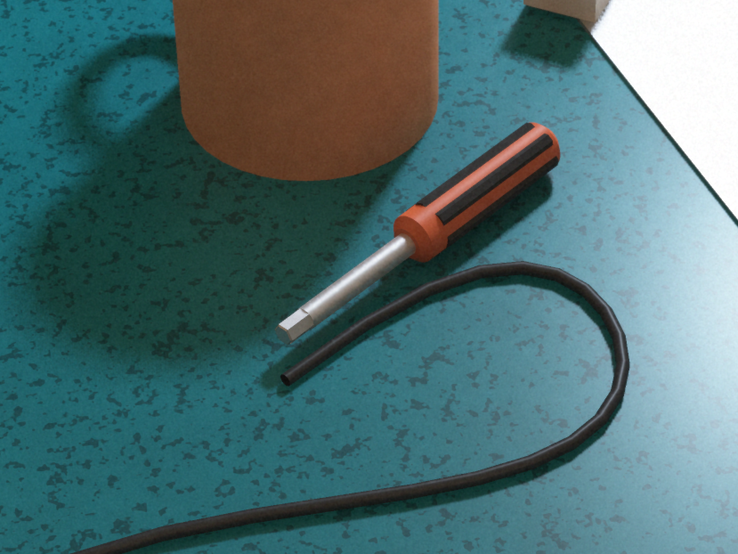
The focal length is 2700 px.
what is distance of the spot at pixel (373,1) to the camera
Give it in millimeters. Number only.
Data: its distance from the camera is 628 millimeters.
628
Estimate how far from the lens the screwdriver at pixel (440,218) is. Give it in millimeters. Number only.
629
